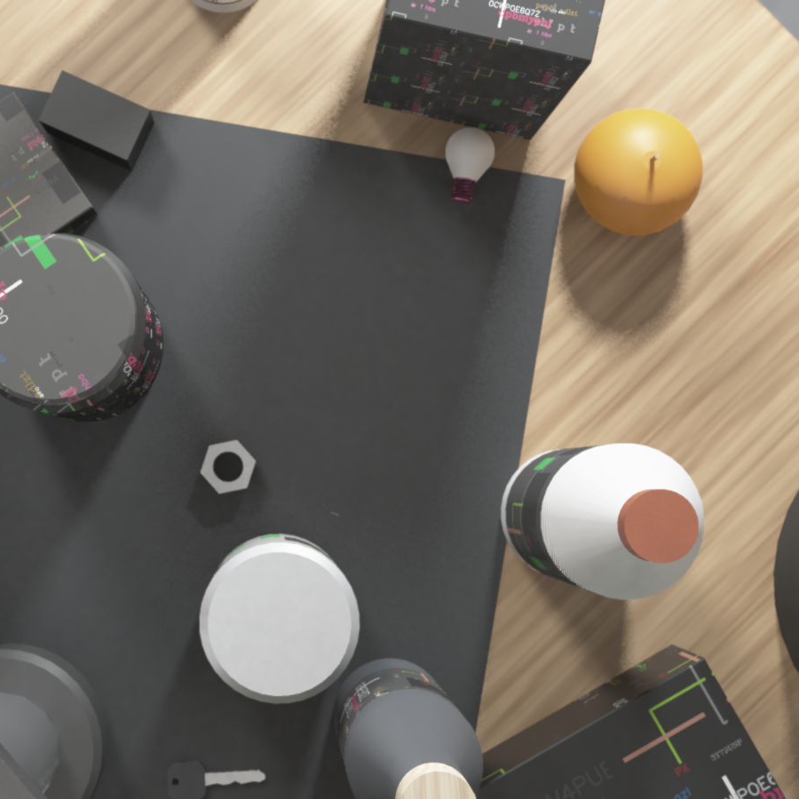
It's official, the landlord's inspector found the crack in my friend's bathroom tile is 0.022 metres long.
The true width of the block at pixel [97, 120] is 0.03 metres.
